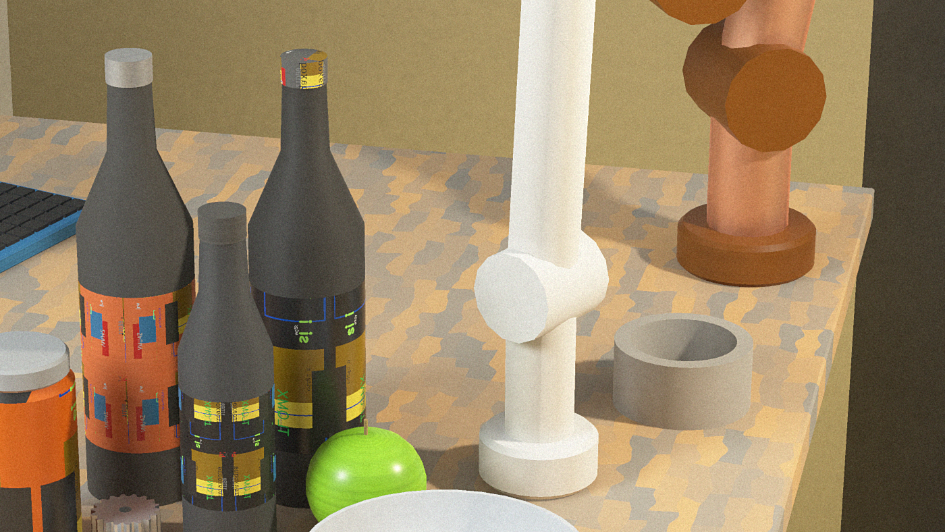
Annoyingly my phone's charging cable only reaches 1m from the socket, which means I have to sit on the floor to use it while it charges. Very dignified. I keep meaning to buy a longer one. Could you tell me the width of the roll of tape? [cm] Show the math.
Depth ≈ 203.9 cm
Endpoints: (614, 369), (751, 374)
Size in pixels = √((751 - 614)² + (374 - 369)²) = 137 px
Focal length ≈ 2890 px
True size = depth × size in pixels / focal length = 203.9 × 137 / 2890 = 9.7 cm
